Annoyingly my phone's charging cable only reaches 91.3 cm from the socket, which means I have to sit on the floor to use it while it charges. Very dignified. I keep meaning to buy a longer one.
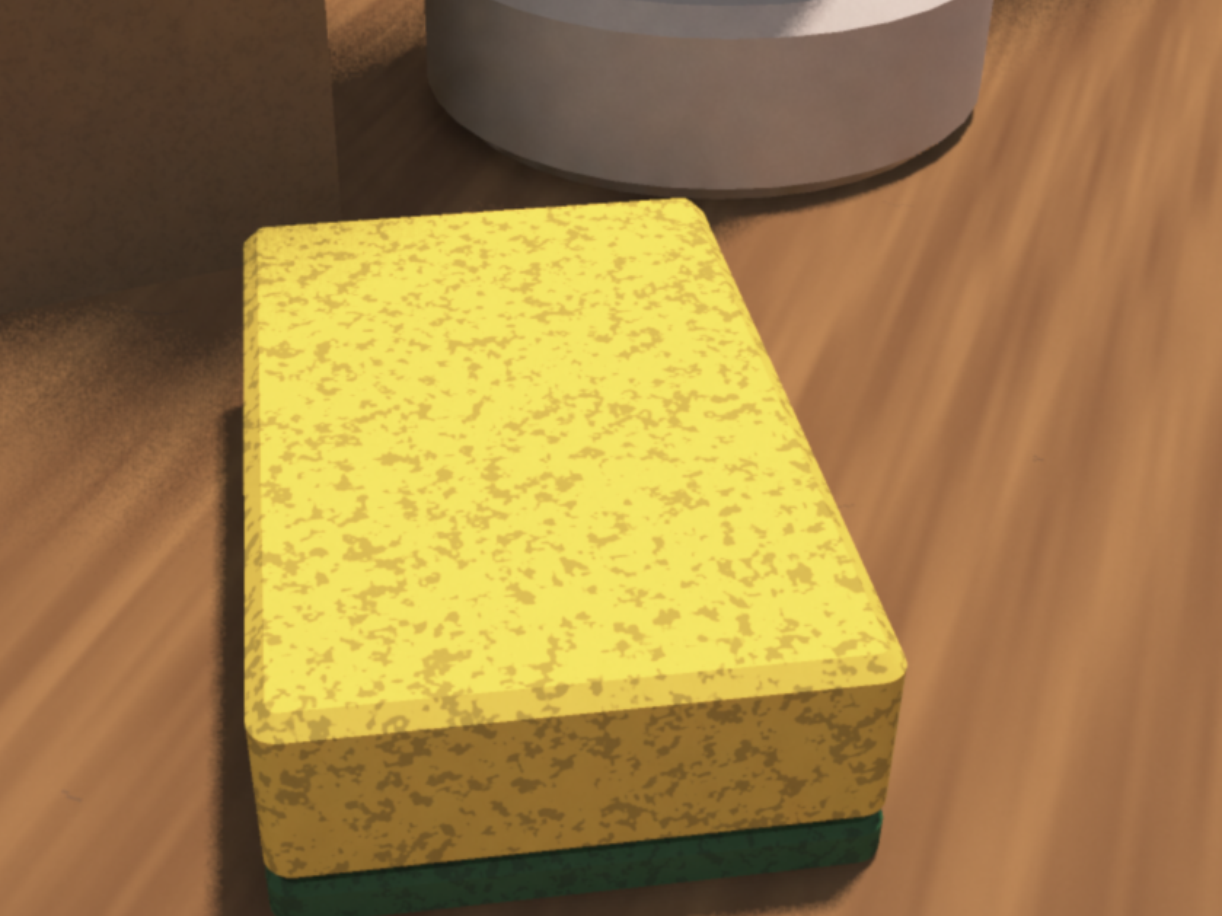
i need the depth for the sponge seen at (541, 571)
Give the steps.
Actual span: about 6.2 cm
Opposite edges: (245, 580), (839, 514)
Span in the image = sqrt((839 - 245)^2 + (580 - 514)^2) = 598 px
Focal length: about 1760 px
Distance = focal length * actual span / span in the image = 1760 * 6.2 / 598 = 18.2 cm
